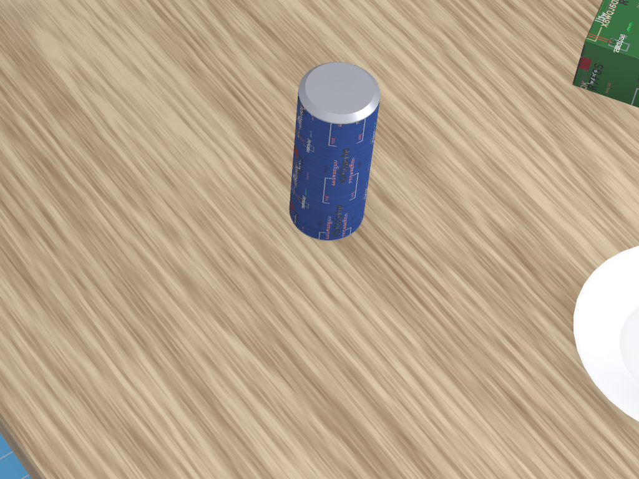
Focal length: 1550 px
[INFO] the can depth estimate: 39.7 in
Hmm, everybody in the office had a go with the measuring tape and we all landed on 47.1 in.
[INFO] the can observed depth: 47.1 in
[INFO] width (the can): 2.4 in
